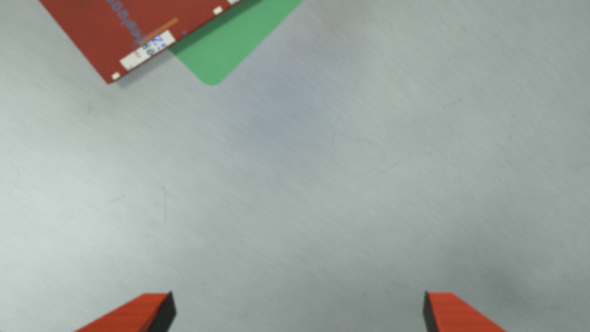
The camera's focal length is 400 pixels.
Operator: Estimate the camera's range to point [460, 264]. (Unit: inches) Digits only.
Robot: 19.9
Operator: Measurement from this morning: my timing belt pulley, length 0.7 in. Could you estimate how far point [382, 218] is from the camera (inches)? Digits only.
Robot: 19.2
